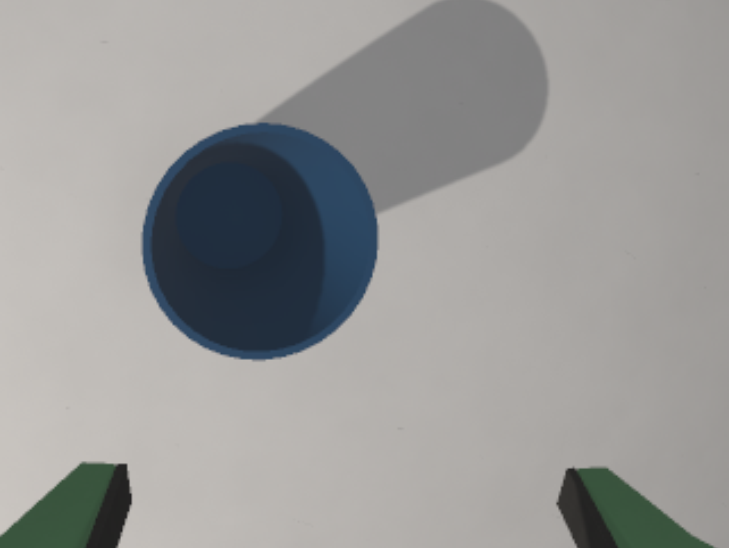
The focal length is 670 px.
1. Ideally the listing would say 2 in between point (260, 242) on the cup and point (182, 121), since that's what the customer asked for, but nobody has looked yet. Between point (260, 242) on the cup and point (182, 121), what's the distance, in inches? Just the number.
2.6
